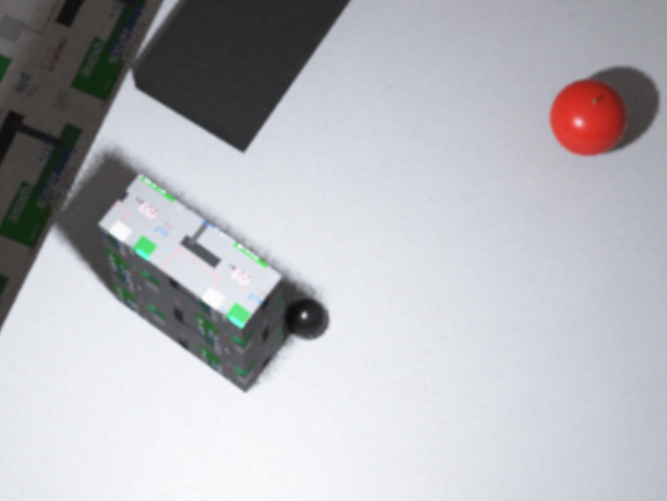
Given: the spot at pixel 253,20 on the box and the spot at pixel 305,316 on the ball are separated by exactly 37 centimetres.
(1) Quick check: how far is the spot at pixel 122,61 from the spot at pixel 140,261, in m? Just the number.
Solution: 1.45
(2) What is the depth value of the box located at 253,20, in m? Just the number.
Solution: 2.45
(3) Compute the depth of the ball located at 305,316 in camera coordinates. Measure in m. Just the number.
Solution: 2.33
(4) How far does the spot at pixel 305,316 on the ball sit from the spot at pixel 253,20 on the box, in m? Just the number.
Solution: 0.37
